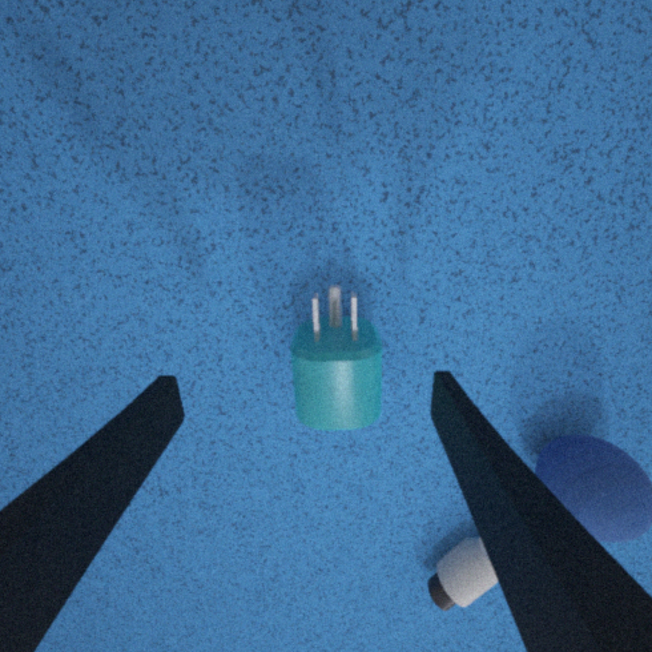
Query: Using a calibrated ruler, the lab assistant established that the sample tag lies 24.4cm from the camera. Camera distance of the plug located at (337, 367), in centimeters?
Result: 9.9
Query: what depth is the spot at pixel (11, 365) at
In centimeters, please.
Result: 14.4
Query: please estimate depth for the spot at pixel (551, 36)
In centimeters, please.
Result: 9.2
